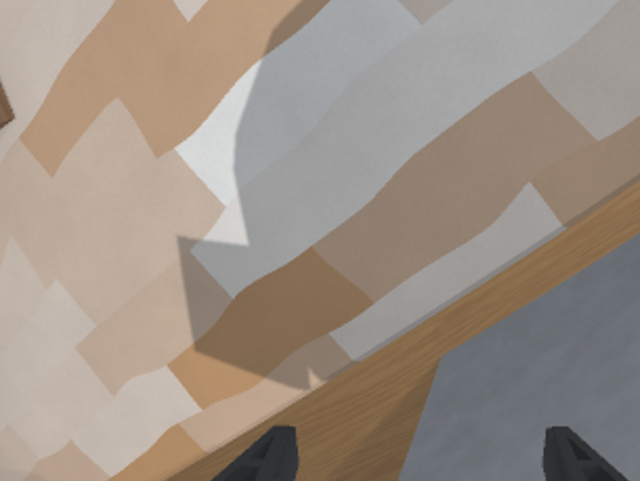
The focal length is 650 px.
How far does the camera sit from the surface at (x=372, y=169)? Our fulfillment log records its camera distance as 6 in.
6 in
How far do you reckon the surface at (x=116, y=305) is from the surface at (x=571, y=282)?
37.4 in
